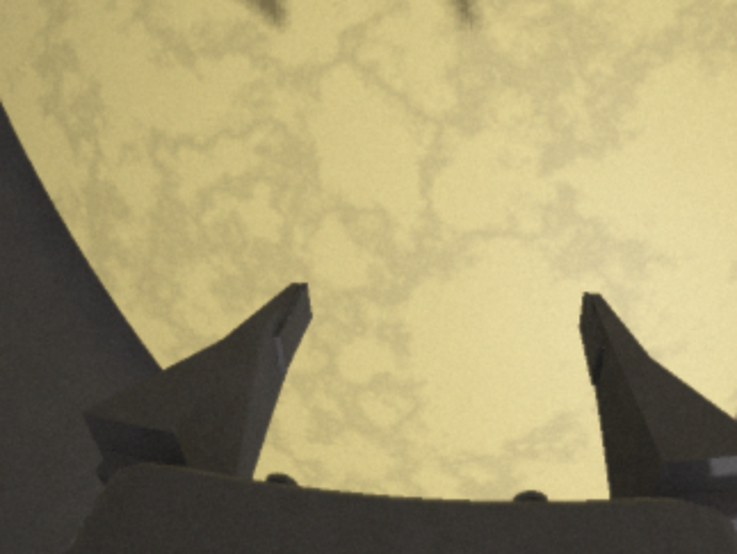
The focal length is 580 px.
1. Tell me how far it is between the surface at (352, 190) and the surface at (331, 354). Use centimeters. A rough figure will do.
9 cm
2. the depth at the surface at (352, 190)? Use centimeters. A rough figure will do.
25 cm
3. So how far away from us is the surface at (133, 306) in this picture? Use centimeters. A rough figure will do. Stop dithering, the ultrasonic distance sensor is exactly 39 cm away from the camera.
31 cm
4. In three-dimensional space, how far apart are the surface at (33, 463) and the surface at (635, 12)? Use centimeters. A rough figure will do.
34 cm
